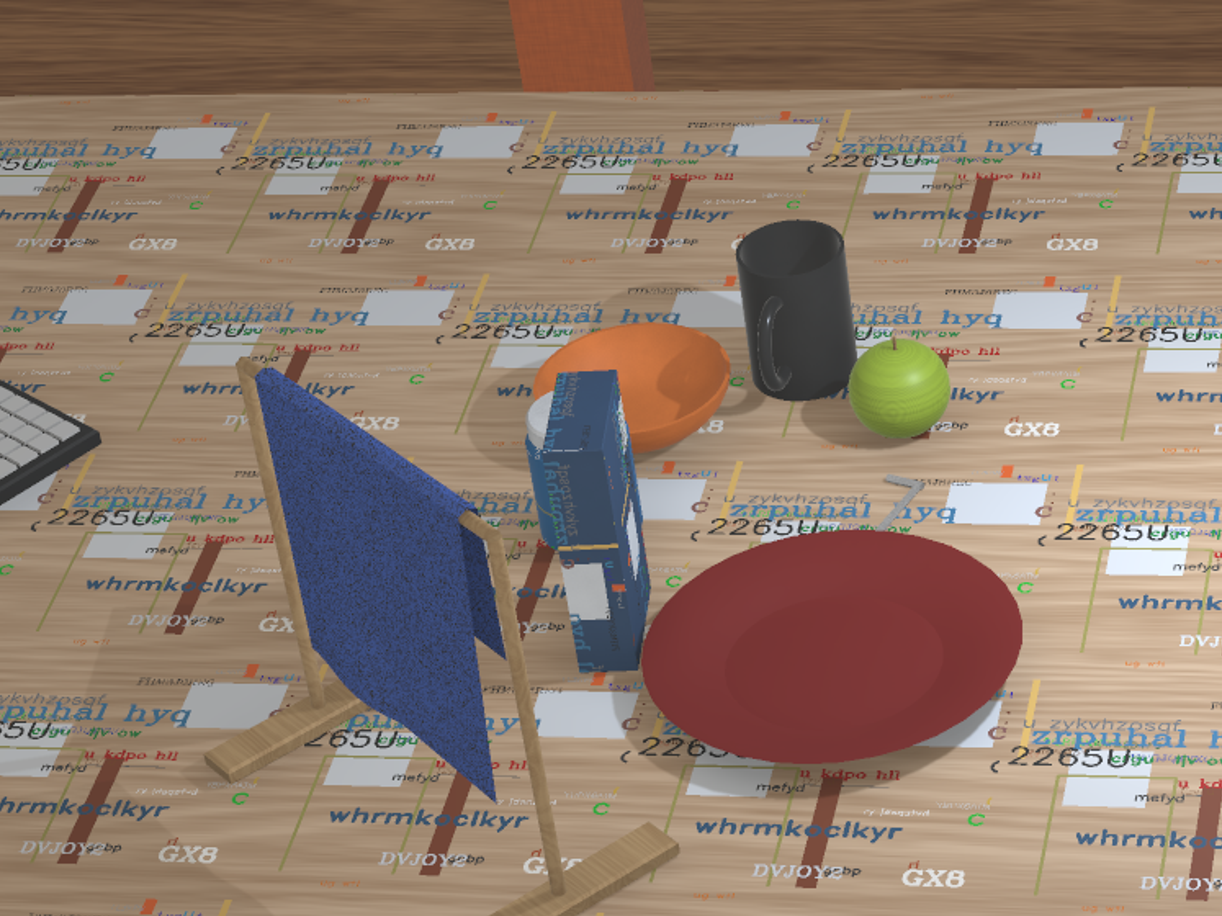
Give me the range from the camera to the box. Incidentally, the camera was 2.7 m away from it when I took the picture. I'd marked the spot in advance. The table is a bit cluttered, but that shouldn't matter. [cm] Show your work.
Distance: about 270.0 cm (from the question)
There's nothing to calculate: the depth is 270.0 cm.
